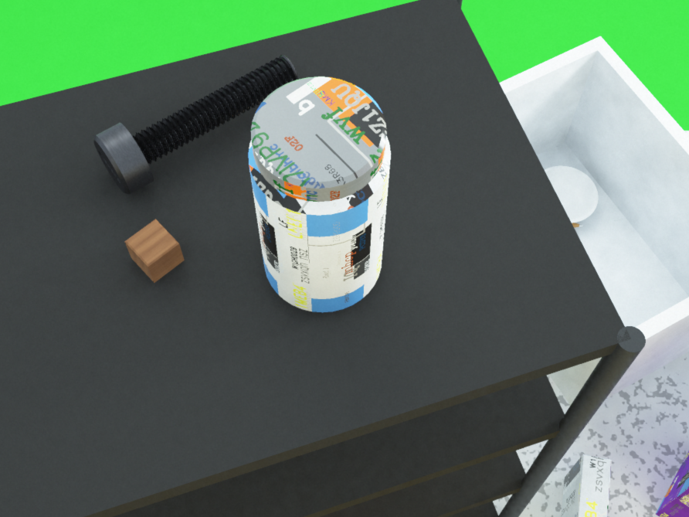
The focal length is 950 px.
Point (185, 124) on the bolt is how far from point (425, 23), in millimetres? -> 176
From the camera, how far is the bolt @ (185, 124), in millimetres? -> 545
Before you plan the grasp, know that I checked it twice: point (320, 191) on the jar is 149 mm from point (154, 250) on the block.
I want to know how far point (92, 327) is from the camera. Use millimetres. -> 542
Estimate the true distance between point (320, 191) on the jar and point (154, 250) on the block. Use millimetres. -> 149
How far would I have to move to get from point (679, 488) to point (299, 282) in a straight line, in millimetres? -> 598
